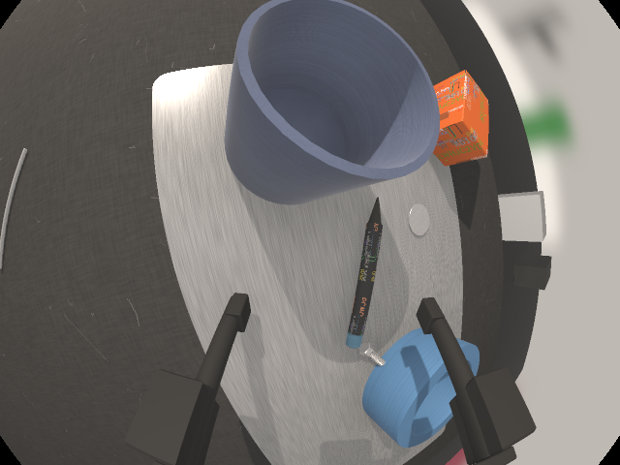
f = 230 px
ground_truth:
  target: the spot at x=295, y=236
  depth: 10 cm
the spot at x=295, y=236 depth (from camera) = 10 cm.
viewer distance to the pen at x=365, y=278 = 11 cm.
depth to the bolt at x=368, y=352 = 11 cm.
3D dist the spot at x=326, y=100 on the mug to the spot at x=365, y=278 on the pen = 9 cm.
